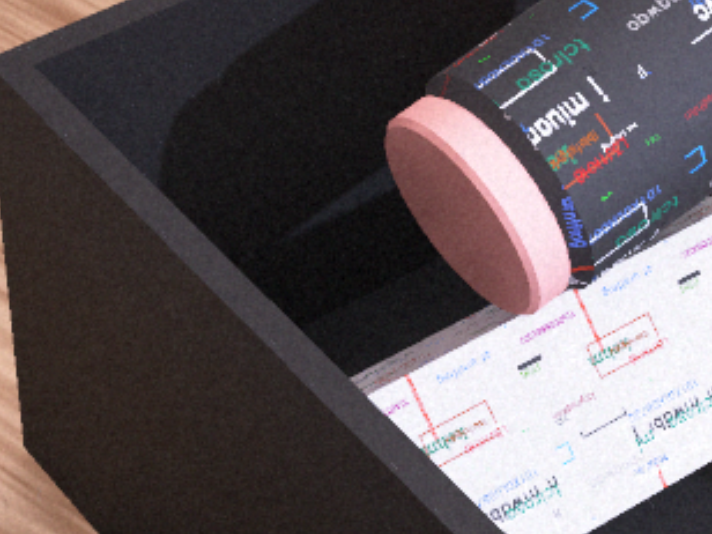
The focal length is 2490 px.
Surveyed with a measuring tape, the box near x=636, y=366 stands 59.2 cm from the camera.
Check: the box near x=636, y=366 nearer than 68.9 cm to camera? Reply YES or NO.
YES
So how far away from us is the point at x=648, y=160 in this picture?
55.8 cm
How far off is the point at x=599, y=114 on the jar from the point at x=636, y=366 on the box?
7 cm
